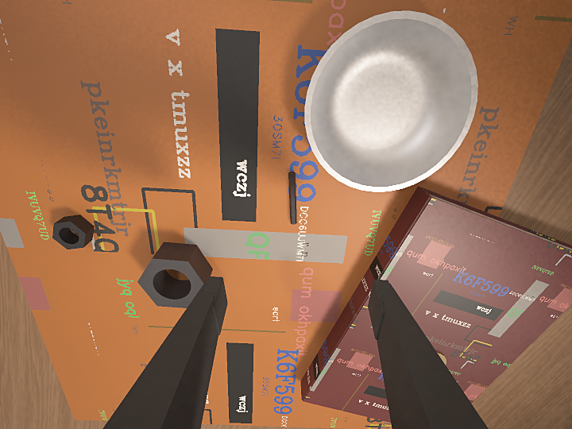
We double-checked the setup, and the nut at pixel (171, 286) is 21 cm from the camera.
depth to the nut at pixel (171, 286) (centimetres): 21
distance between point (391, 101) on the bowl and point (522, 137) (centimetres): 8.2
